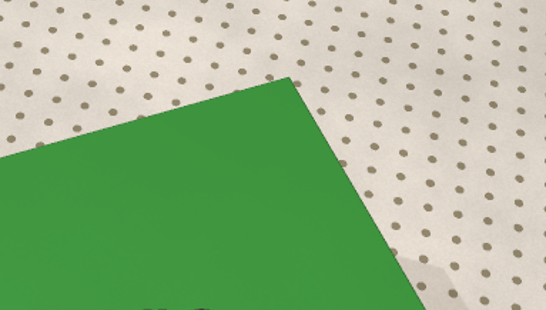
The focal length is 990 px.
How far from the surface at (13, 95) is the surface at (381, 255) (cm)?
15.1 centimetres

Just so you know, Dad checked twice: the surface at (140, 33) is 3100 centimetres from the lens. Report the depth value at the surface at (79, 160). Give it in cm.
23 centimetres

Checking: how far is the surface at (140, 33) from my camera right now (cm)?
About 34.6 centimetres, going by the photo. Is 3100 centimetres a typo?

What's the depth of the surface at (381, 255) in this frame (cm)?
22.9 centimetres

